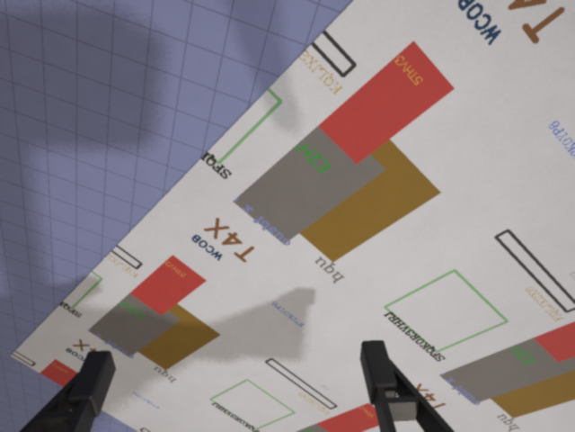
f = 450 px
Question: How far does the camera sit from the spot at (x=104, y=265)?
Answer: Approximately 16.1 centimetres

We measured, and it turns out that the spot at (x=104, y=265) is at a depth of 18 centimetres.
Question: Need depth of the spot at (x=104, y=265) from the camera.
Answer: 18 centimetres

